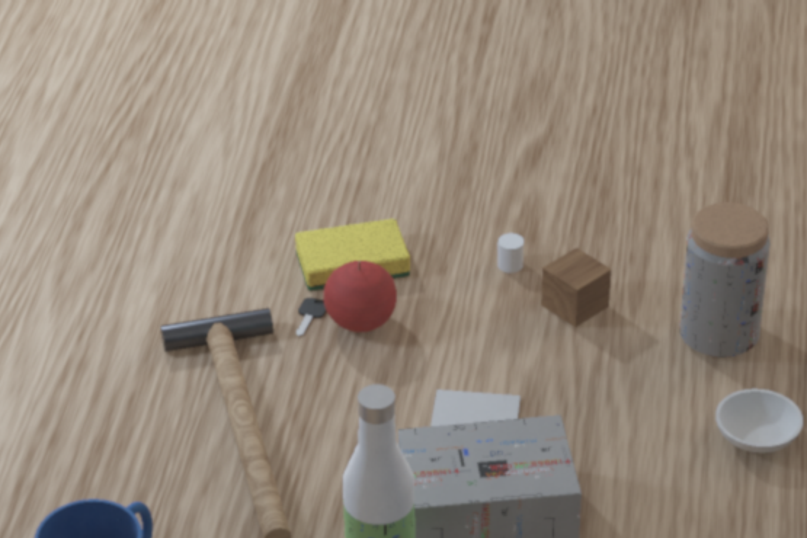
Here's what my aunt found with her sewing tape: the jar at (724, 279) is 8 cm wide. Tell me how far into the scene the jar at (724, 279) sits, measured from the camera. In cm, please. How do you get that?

Actual size = 8.0 cm (from the question)
Edges: (684, 275), (765, 284)
Size in the image = sqrt((765 - 684)^2 + (284 - 275)^2) = 81 px
Focal length ≈ 2240 px
Depth = focal length * actual size / size in the image = 2240 * 8.0 / 81 = 221.2 cm
